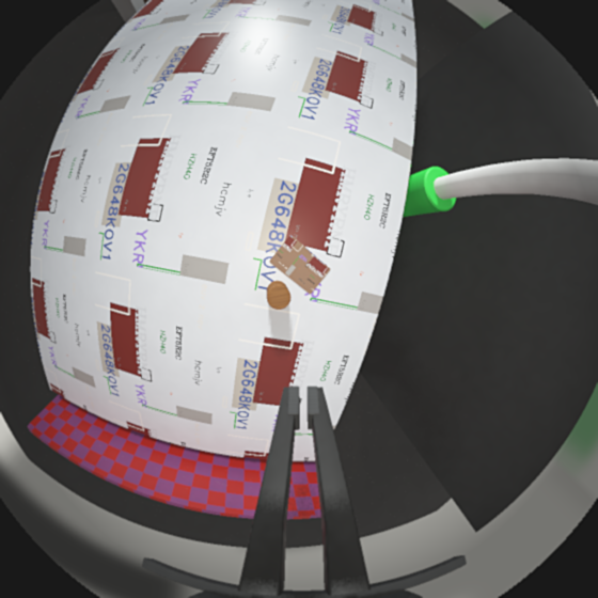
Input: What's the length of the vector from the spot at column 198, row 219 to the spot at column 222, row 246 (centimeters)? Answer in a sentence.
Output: The straight-line distance between the spot at column 198, row 219 and the spot at column 222, row 246 is 6 centimeters.
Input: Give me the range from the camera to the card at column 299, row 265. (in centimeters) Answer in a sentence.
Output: In camera coordinates, the card at column 299, row 265 has a depth of 34.8 centimeters.
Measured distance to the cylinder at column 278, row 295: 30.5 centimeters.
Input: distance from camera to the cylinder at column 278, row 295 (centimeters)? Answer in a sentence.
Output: Relative to the camera, the cylinder at column 278, row 295 sits at a depth of 30.5 centimeters.
